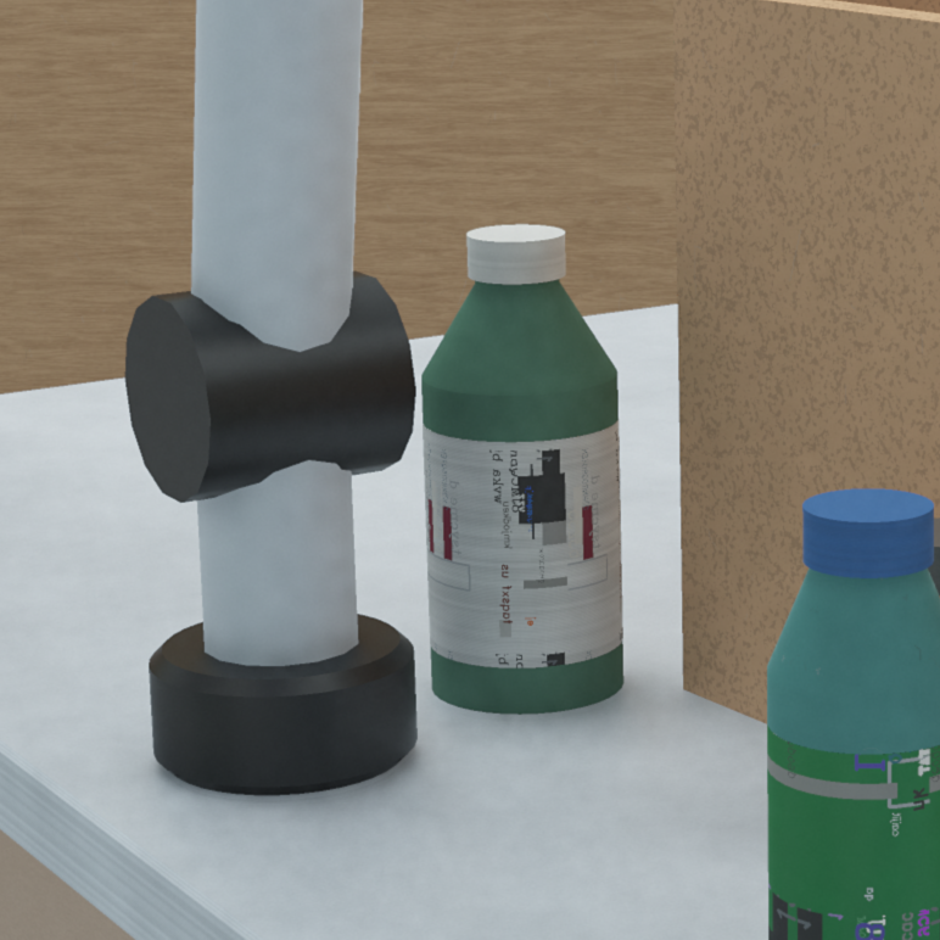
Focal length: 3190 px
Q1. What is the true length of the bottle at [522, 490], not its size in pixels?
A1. Somewhere around 15 centimeters.

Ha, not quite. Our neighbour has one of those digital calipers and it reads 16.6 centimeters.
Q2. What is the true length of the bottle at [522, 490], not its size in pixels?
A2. 16.6 centimeters.

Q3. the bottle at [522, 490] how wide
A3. 6.6 centimeters

